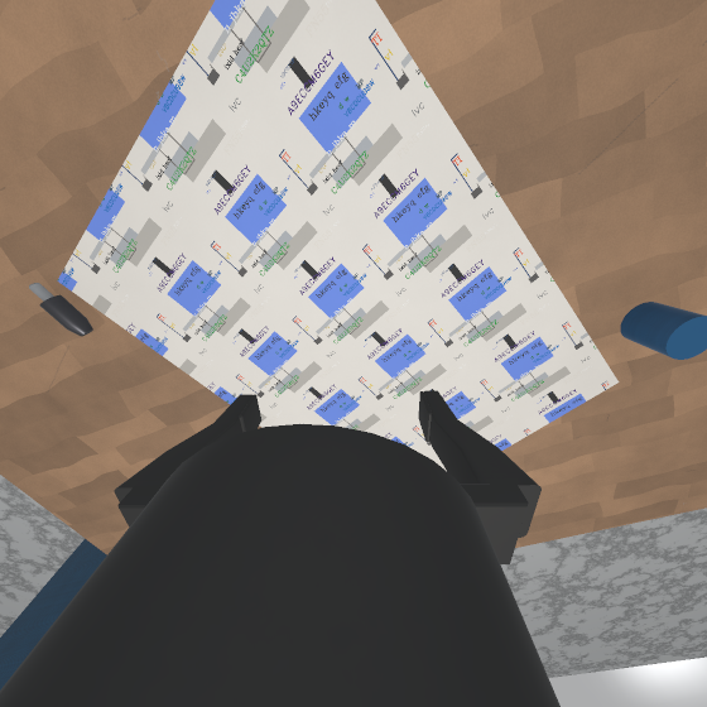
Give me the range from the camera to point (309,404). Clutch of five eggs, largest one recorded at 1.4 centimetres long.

Measured from the camera, point (309,404) is 20 centimetres away.

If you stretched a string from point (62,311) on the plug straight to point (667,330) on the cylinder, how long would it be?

The direct distance between point (62,311) on the plug and point (667,330) on the cylinder works out to 34 centimetres.

